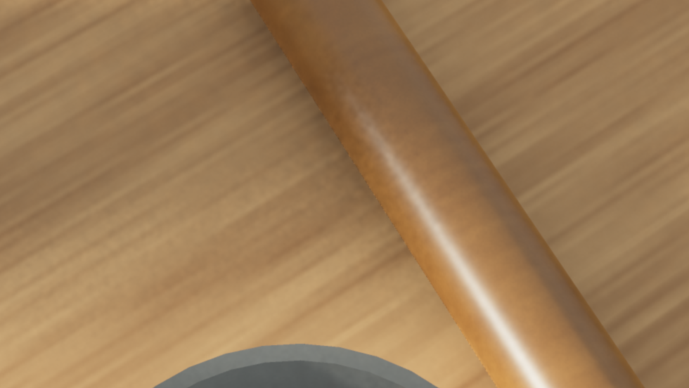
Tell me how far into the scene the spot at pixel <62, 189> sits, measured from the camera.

About 0.508 m.

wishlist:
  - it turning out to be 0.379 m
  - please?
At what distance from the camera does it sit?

About 0.508 m.

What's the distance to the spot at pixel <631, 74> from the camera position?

About 0.526 m.

